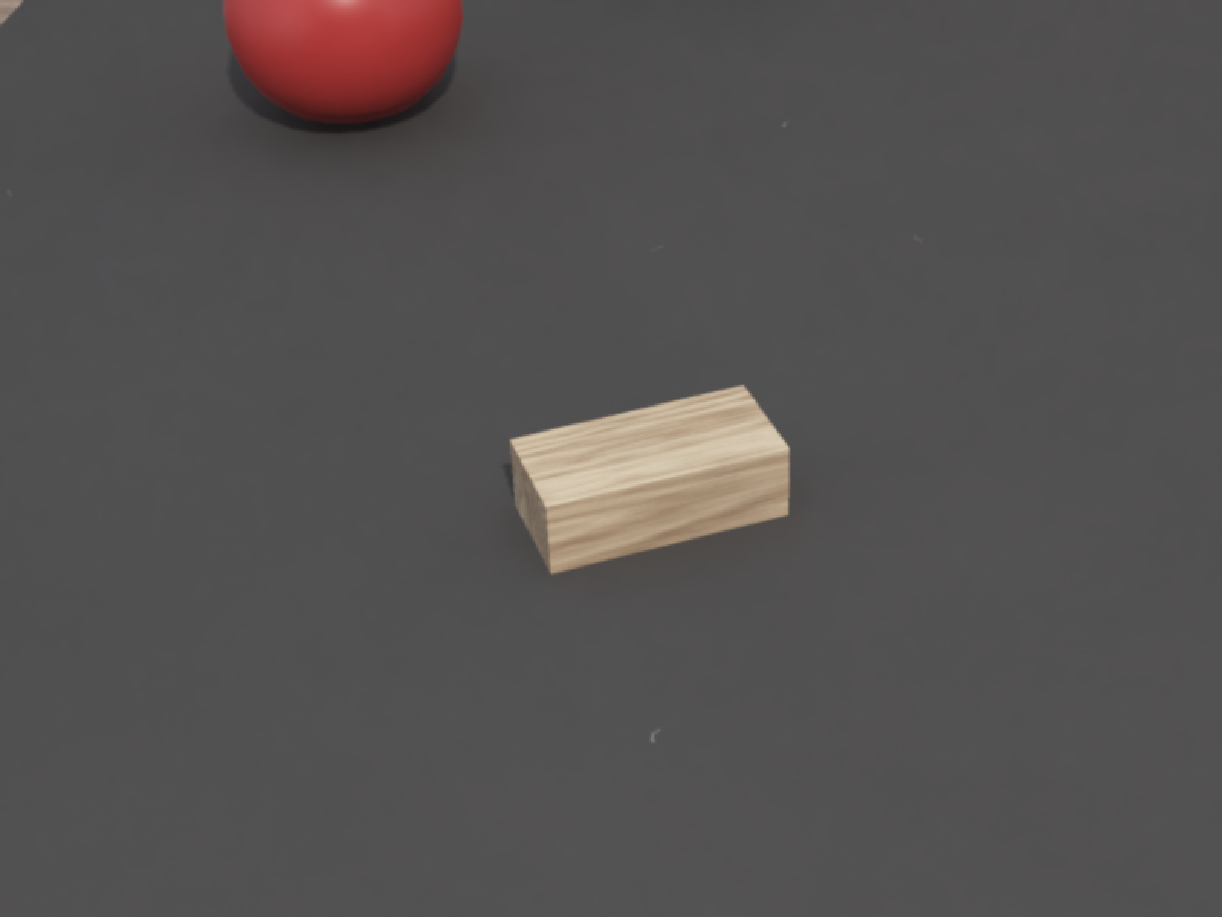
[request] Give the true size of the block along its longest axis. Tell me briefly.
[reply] It comes to about 5.5 cm.
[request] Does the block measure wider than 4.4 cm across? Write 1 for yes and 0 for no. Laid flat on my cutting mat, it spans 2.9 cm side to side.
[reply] 0
